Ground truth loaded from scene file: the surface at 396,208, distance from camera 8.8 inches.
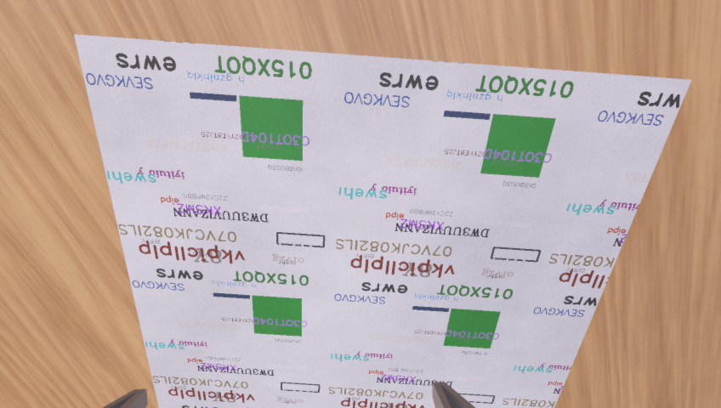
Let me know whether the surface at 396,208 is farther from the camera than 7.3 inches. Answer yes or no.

yes

